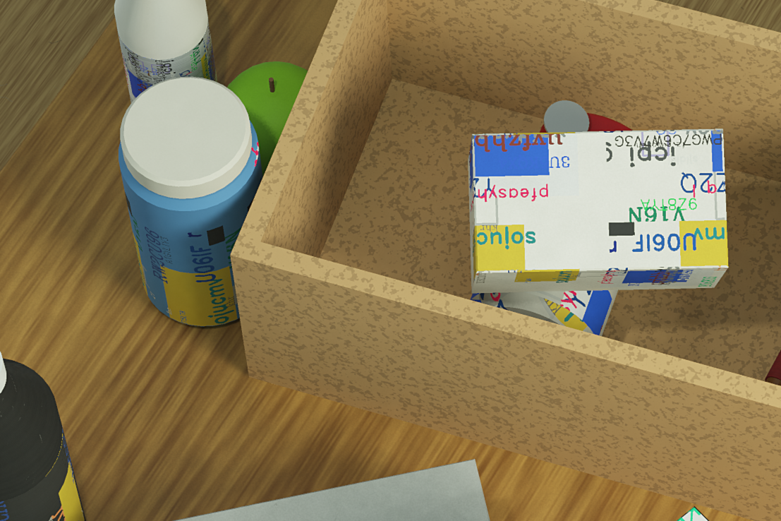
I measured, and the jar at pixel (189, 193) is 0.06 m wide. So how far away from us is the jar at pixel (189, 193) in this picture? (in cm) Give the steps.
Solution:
Actual size ~ 6.0 cm (as stated)
Edges: (129, 213), (256, 190)
Size in the image = sqrt((256 - 129)**2 + (213 - 190)**2) = 129 px
Focal length ~ 3590 px
Distance from the camera = focal length * actual size / size in the image = 3590 * 6.0 / 129 = 167.0 cm
